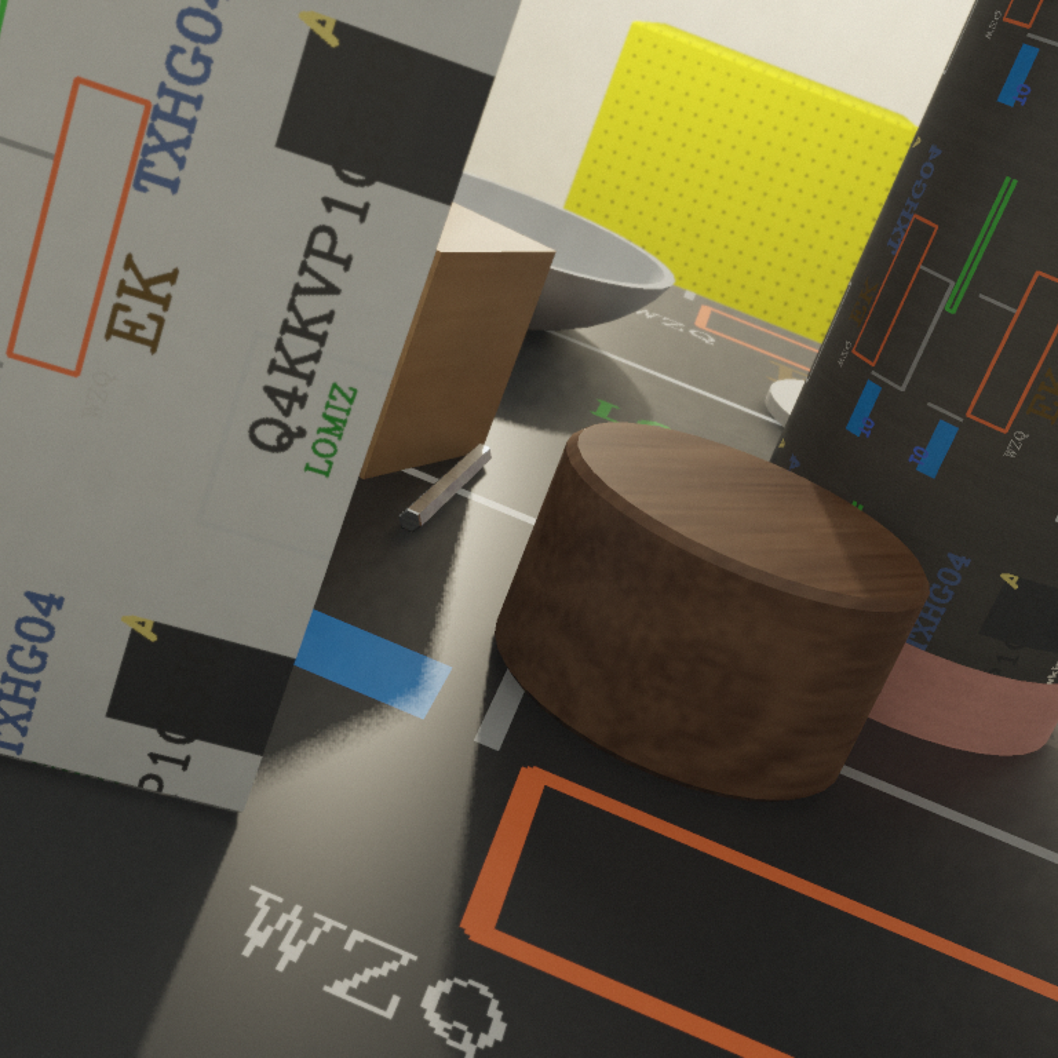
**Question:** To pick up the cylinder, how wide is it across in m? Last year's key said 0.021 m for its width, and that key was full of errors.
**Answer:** 0.055

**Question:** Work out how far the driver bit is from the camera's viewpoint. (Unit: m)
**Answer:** 0.283

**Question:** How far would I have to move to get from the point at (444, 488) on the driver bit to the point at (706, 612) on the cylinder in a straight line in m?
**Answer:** 0.086

